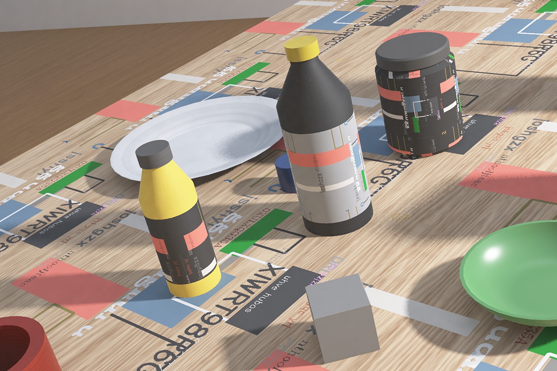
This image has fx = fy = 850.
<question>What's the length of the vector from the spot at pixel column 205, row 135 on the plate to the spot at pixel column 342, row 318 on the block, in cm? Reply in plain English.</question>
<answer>That's roughly 49.8 centimetres.</answer>
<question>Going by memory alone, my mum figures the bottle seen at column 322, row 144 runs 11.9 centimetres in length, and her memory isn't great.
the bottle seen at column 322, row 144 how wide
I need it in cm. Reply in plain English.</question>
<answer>Around 6.8 centimetres across.</answer>
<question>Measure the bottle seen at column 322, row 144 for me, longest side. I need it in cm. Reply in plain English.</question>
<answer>About 19.2 centimetres, I think.</answer>
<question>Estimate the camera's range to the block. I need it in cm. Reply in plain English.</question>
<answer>Its depth is about 64.1 centimetres.</answer>
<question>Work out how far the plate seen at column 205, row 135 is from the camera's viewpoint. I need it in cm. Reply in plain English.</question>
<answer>Approximately 108.9 centimetres.</answer>
